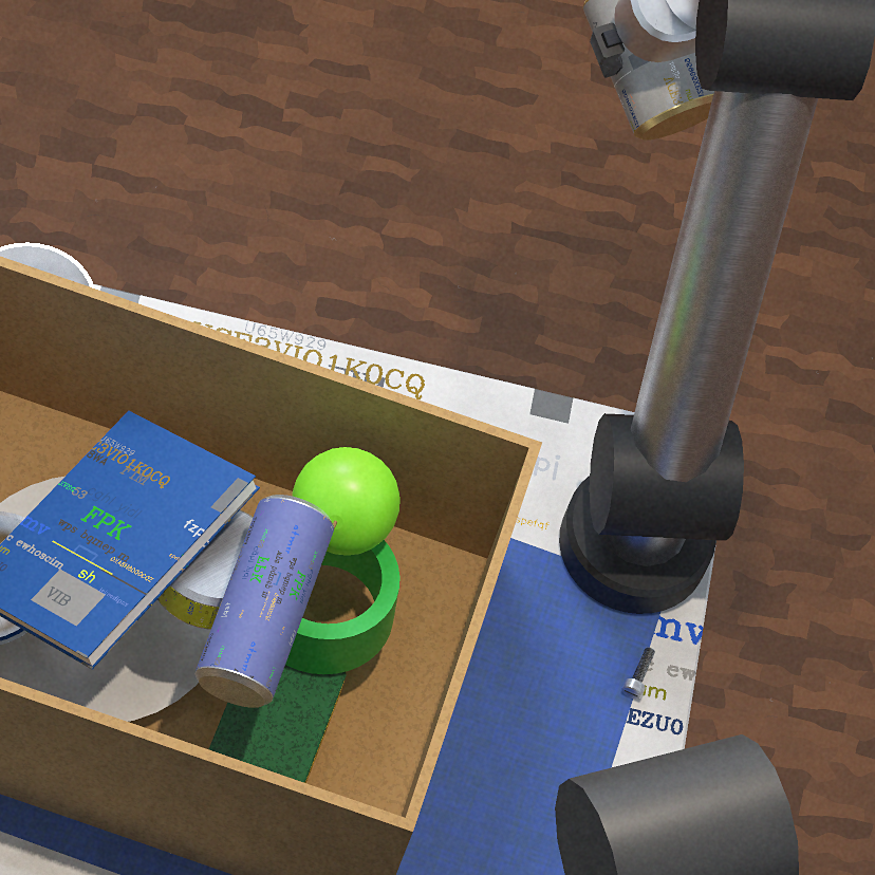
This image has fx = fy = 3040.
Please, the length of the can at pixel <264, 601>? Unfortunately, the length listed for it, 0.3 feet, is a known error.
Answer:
I'd say 0.5 feet.
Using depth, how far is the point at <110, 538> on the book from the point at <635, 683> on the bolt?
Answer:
That's roughly 1.3 feet.
